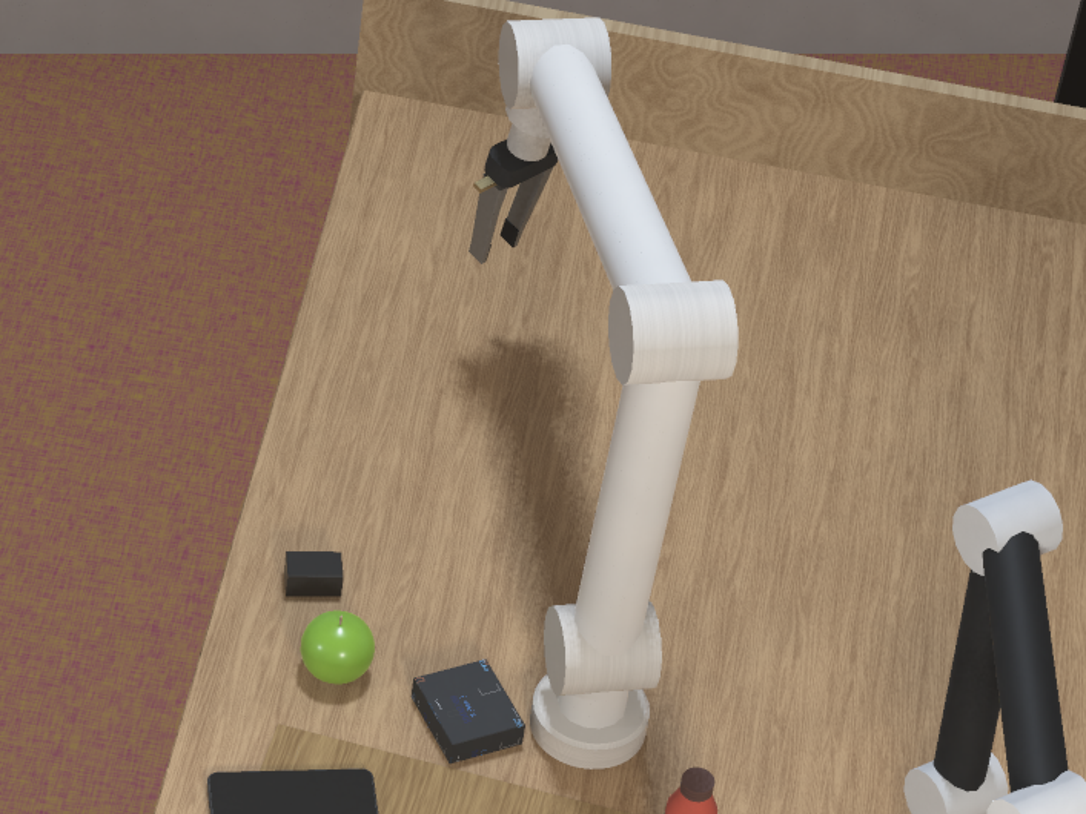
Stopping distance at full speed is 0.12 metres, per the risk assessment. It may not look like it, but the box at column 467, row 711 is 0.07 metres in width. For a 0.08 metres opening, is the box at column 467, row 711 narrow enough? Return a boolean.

true

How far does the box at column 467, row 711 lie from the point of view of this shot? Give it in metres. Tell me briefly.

3.21 metres from the camera.

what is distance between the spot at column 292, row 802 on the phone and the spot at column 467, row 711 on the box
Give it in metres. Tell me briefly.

I get 0.17 metres.

